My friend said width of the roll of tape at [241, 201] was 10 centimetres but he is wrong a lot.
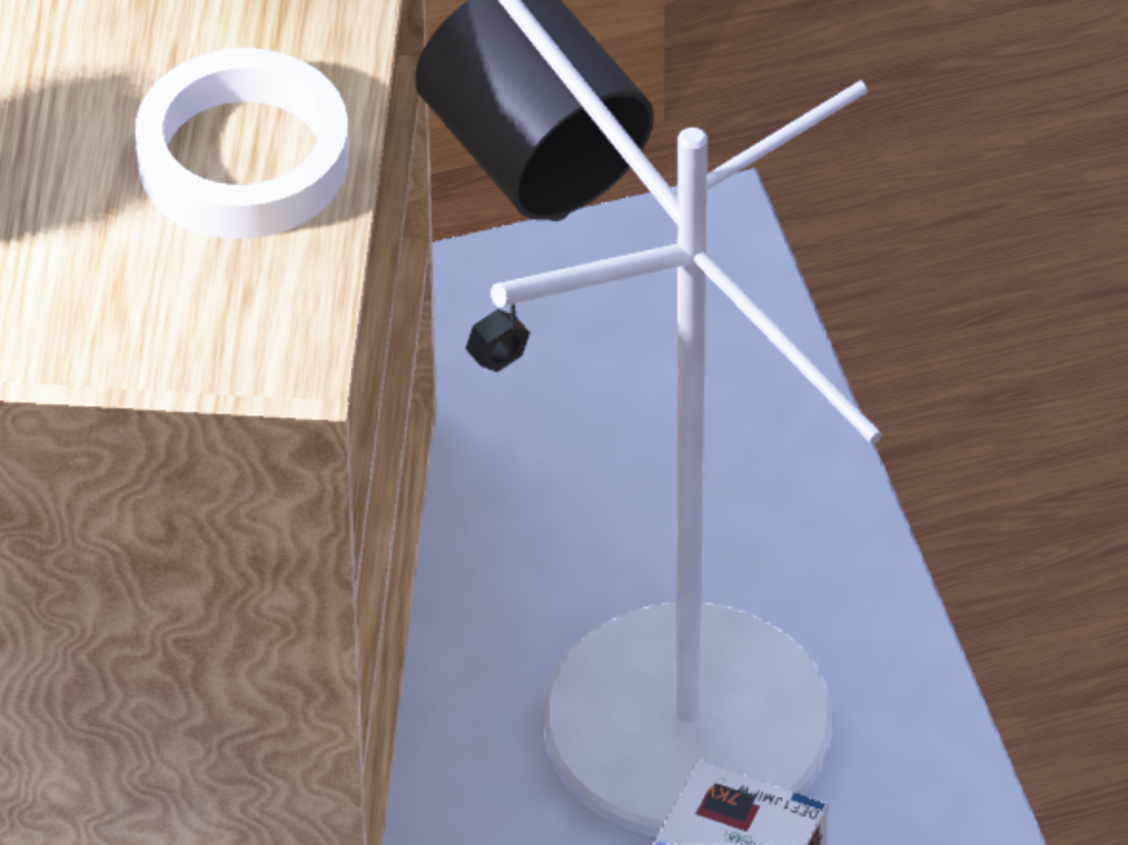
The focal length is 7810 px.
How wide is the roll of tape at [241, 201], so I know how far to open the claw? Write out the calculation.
Depth ≈ 371.9 cm
Edge pixels: (138, 144), (346, 144)
Span in the image = 346 - 138 = 208 px
Actual span = depth × span in the image / focal length = 371.9 × 208 / 7810 = 9.9 cm
